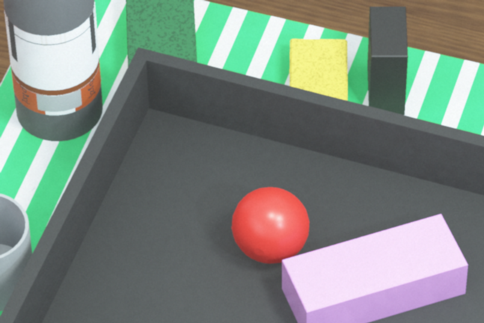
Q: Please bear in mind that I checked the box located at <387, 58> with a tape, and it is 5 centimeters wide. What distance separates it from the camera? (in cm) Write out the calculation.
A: Actual span ≈ 5.0 cm (given)
Edges: (367, 60), (407, 60)
Span in pixels = 407 - 367 = 40 px
Focal length ≈ 2610 px
Distance = focal length × actual span / span in pixels = 2610 × 5.0 / 40 = 326.2 cm
